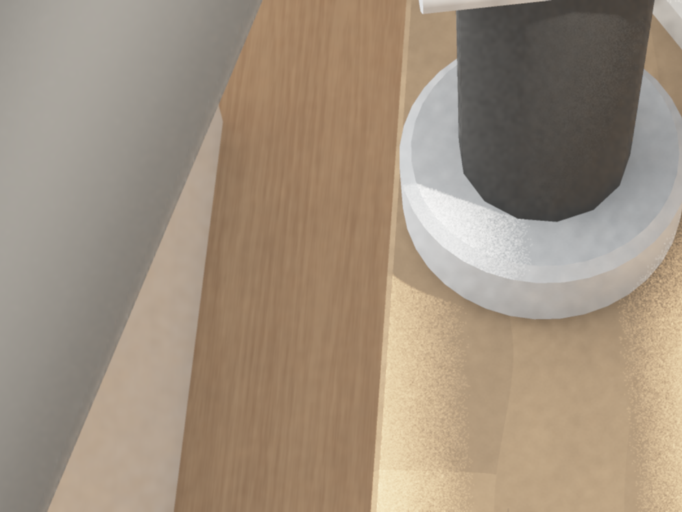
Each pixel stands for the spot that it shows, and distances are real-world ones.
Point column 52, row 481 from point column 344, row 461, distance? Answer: 1301 millimeters.
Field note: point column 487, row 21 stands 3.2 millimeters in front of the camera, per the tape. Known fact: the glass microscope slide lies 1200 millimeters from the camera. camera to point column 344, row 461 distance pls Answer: 1513 millimeters.
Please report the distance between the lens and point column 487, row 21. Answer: I think there's been a mix-up: it looks like 450 millimeters, not 3.2 millimeters.
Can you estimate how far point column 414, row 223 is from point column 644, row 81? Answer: 90 millimeters.
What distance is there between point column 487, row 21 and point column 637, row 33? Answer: 43 millimeters.
